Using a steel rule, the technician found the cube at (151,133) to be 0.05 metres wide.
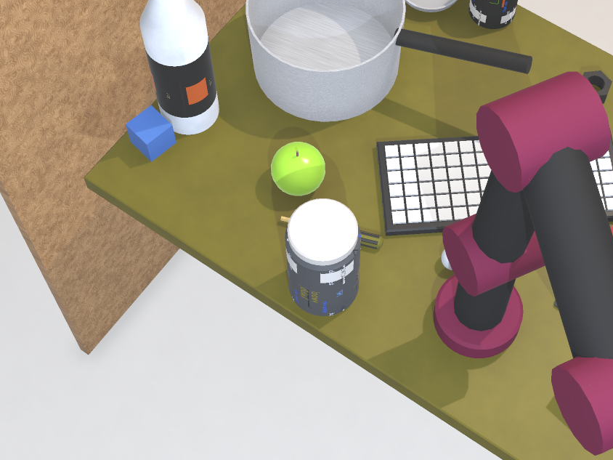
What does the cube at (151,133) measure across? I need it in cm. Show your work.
True size ≈ 5.0 cm (given)
There's nothing to calculate: the width is 5.0 cm.
